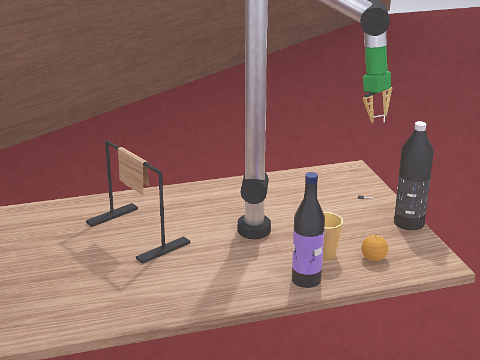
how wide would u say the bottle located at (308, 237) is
0.07 metres.
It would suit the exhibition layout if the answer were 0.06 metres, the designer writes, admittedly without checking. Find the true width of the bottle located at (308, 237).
0.07 metres.
